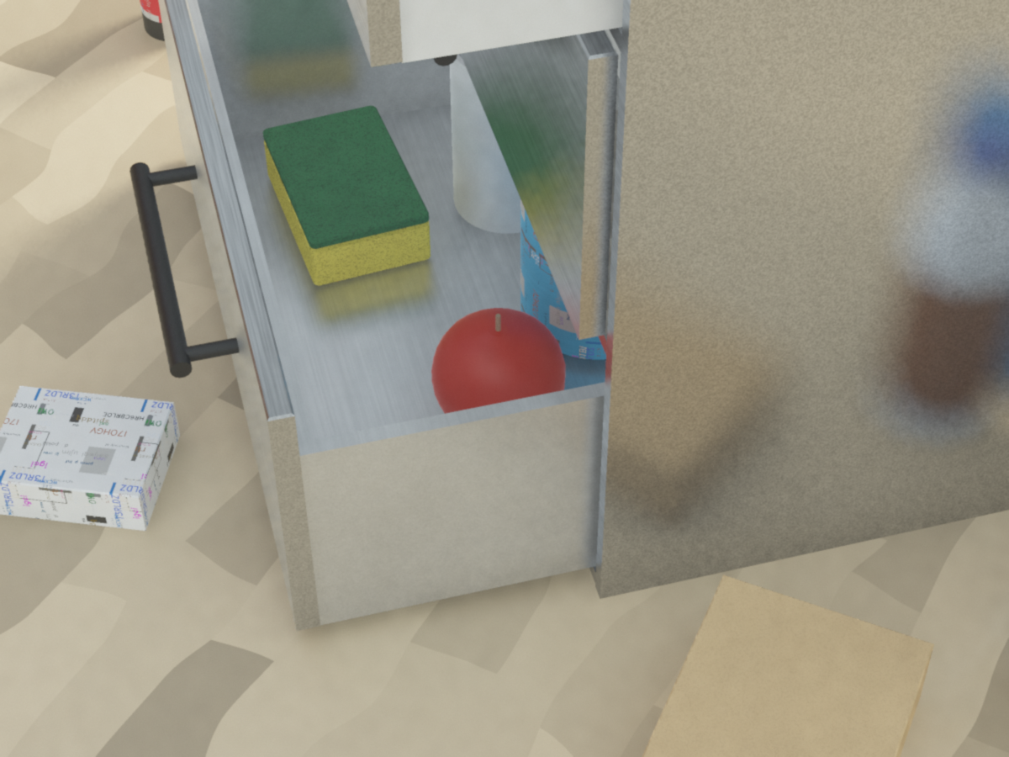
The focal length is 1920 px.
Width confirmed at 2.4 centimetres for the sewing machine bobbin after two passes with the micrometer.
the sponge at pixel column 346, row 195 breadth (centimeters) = 7.7
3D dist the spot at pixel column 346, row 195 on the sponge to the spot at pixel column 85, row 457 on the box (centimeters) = 22.3
